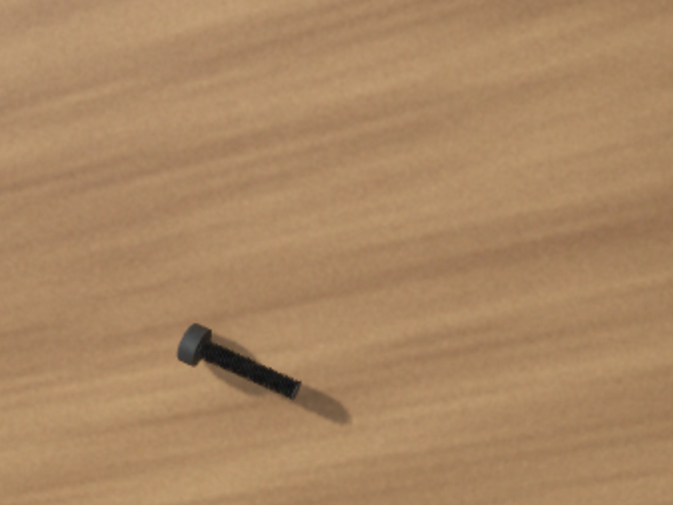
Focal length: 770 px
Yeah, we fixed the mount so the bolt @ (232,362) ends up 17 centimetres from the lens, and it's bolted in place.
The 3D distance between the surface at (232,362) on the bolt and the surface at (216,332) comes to 1 centimetre.
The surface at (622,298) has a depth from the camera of 16 centimetres.
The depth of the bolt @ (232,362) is 17 centimetres.
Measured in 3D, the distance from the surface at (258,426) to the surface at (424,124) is 8 centimetres.
